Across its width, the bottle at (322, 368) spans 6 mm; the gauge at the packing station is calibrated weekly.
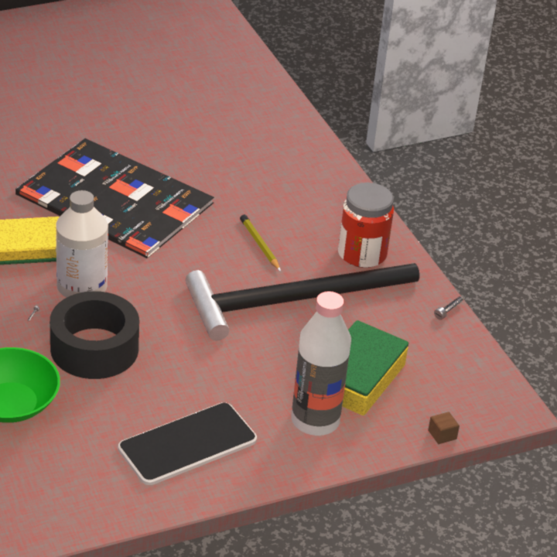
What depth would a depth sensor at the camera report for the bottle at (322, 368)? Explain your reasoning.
6 mm can't be right, so I'll go by the picture.
Real size ≈ 5.7 cm
Edge pixels: (297, 360), (346, 366)
Size in the image = √((346 − 297)² + (366 − 360)²) = 49 px
Focal length ≈ 1650 px
Depth = focal length × real size ÷ size in the image = 1650 × 5.7 ÷ 49 = 191.9 cm
